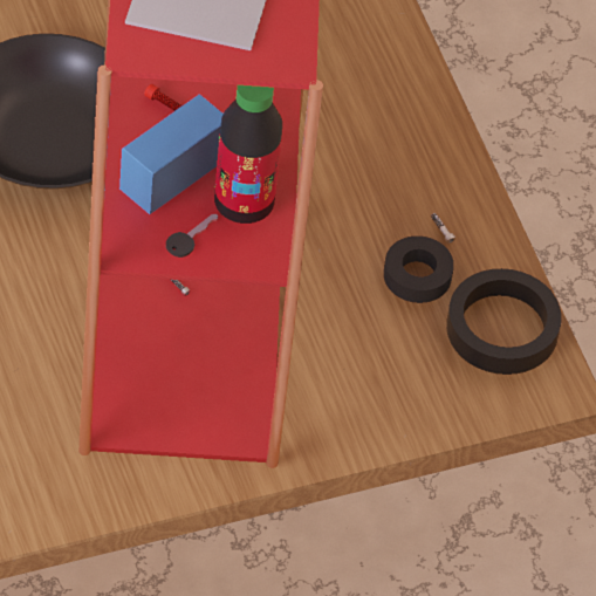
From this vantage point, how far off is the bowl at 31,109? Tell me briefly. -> The depth is 388 centimetres.
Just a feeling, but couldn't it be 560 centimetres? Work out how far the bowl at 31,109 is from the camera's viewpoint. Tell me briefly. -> It's 388 centimetres away.
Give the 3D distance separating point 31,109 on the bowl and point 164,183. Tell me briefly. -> Close to 44 centimetres.
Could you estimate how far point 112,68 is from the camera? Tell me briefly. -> Estimated at 325 centimetres.
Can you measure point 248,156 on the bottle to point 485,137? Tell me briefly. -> That's roughly 167 centimetres.
